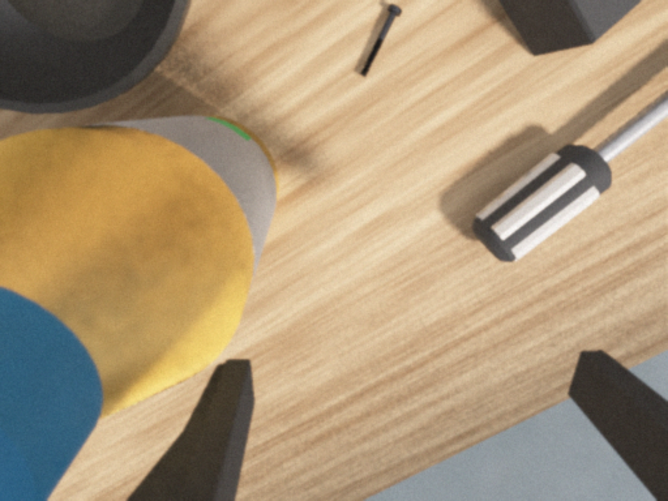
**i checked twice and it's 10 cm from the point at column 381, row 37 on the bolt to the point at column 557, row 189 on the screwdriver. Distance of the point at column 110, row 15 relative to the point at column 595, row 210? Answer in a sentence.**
I get 24 cm.

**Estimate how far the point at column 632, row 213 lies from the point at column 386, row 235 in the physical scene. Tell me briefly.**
Straight line: 13 cm.

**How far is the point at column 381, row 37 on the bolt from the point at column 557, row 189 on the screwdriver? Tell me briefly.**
Straight line: 10 cm.

